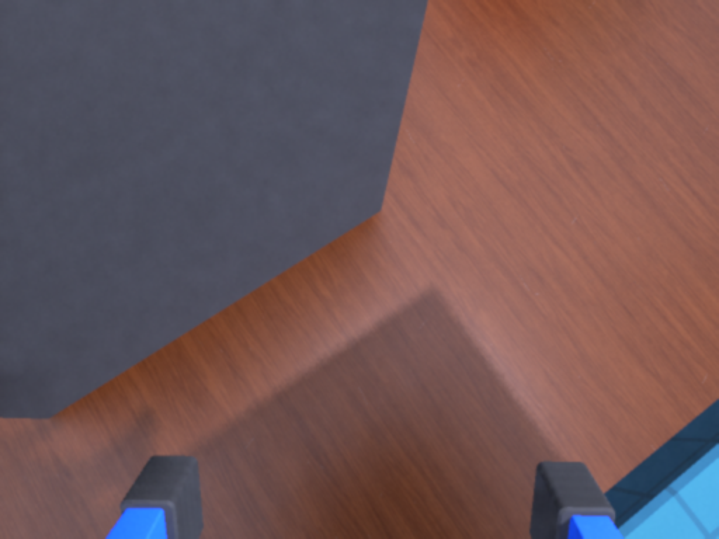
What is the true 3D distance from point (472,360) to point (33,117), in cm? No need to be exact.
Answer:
81
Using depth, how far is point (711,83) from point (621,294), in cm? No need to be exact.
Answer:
55
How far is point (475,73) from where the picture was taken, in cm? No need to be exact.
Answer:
117
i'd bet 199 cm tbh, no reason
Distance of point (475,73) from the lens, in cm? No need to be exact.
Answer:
117
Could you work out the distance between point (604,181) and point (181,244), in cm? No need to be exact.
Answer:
86
